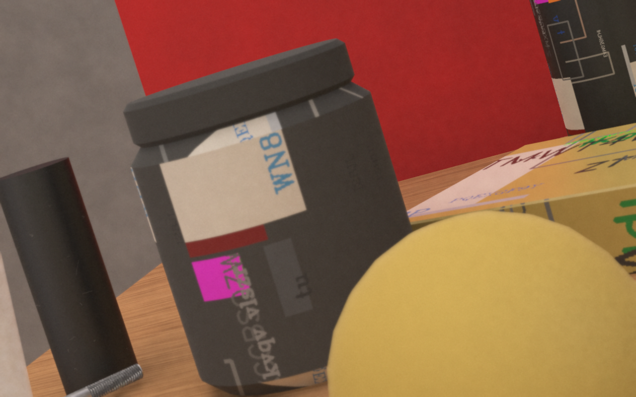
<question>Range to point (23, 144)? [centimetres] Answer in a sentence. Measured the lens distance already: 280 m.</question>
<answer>280 m can't be right. It looks like about 280 cm.</answer>
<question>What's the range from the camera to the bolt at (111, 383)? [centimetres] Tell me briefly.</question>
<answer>About 52 cm.</answer>
